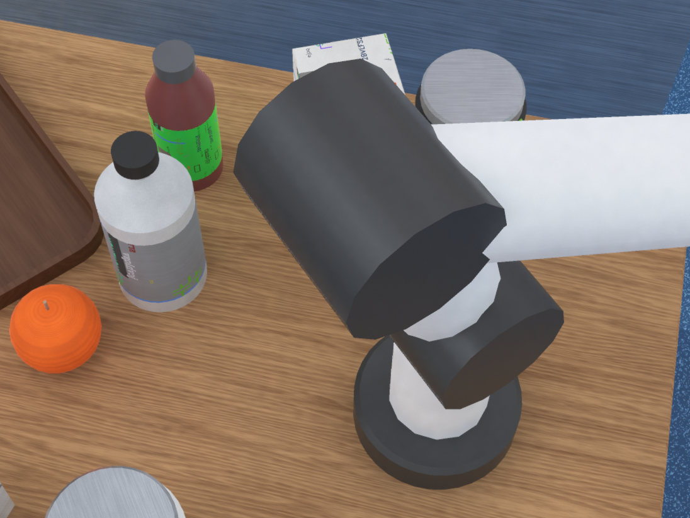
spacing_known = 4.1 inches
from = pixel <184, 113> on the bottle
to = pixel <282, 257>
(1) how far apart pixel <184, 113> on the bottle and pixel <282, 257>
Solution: 4.1 inches
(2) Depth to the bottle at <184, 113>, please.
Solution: 27 inches
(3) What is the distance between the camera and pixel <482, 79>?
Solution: 27.1 inches
